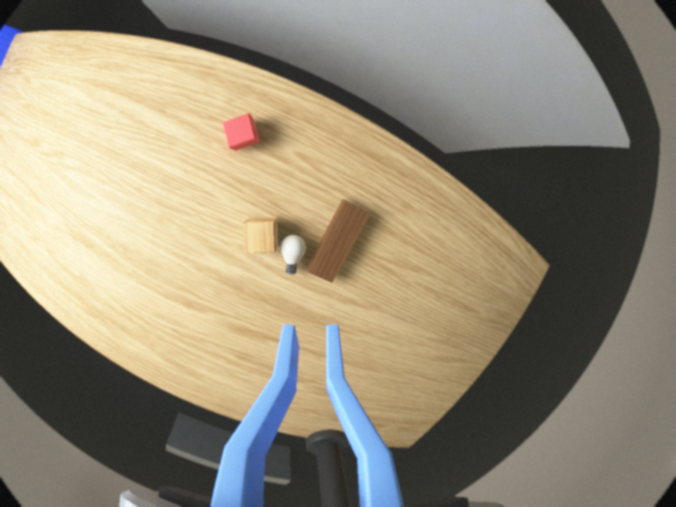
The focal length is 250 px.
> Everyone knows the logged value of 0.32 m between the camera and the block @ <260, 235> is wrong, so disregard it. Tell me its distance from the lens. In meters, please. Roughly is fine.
0.26
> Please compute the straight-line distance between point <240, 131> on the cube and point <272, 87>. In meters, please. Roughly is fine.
0.07
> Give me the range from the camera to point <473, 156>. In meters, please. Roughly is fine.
1.04
